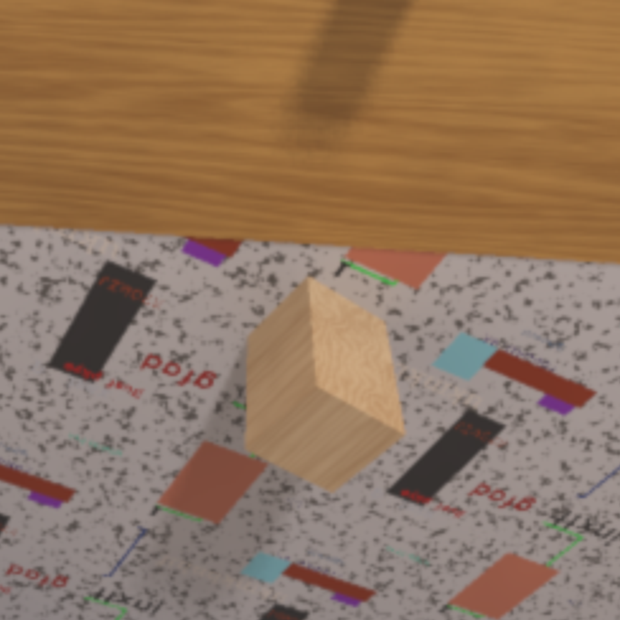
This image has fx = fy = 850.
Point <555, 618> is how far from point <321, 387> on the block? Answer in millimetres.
292 mm.
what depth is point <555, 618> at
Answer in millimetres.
519 mm.
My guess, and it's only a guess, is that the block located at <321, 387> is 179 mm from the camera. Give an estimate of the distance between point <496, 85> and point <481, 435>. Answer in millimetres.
182 mm.
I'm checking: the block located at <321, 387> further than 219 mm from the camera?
Yep.
